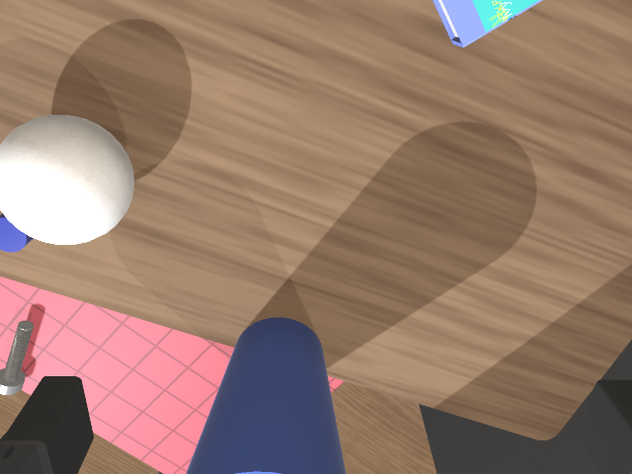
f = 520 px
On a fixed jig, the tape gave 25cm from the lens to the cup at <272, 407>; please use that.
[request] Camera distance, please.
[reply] 25cm.
